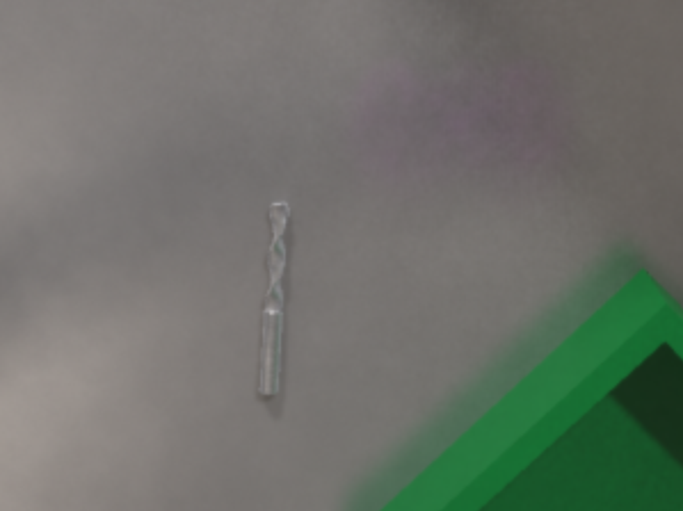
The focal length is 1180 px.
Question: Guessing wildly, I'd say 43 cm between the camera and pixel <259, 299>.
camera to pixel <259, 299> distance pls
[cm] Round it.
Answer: 35

